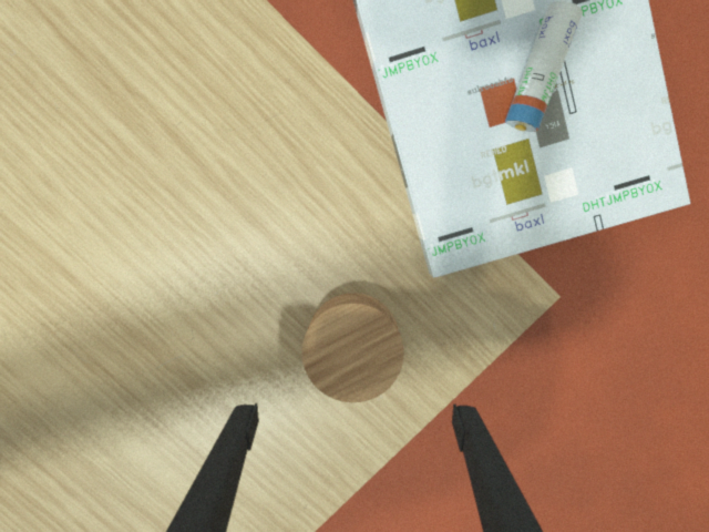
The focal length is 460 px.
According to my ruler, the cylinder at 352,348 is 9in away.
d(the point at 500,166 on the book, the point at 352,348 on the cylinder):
5in
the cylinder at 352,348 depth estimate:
9in
